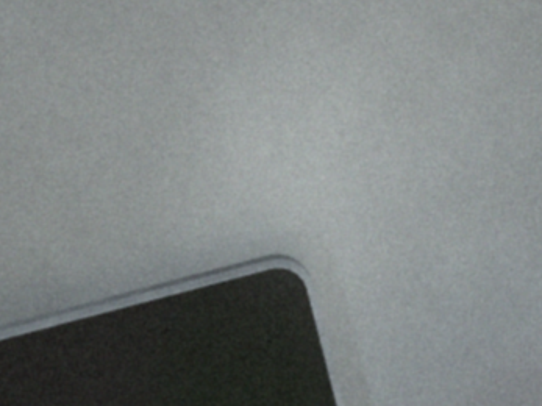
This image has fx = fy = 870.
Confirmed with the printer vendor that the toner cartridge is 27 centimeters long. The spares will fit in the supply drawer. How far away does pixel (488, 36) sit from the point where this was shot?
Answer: 24 centimeters or so.
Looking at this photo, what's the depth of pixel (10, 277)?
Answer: It's about 24 centimeters away.
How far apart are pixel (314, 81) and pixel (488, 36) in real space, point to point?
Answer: Straight line: 5 centimeters.
